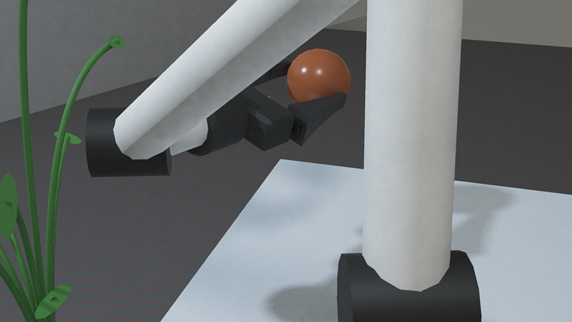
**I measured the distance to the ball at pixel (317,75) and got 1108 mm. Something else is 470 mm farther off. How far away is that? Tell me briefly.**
That would be 1578 mm.

